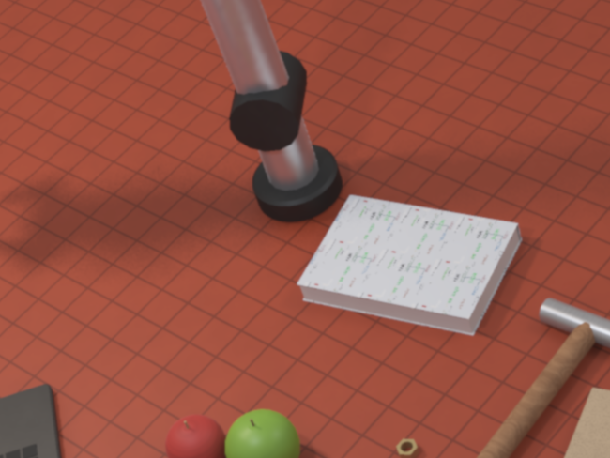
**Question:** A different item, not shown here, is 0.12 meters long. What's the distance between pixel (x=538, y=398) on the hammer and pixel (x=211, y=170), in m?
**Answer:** Roughly 0.58 meters

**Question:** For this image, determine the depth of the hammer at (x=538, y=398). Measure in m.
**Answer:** Roughly 1.75 meters

